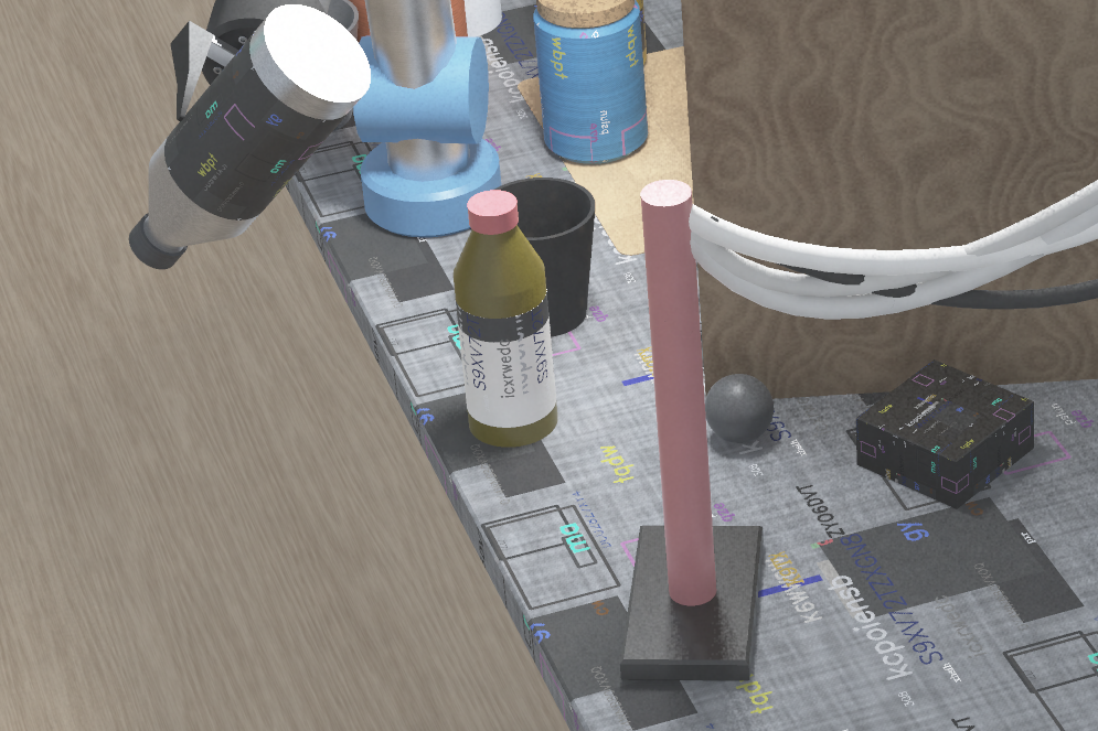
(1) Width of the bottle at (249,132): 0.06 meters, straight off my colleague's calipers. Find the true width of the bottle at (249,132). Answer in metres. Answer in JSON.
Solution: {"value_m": 0.06}
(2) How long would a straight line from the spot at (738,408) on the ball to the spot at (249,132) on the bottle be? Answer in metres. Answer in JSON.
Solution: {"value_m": 0.41}
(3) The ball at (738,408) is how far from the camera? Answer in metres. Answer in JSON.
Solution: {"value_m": 2.05}
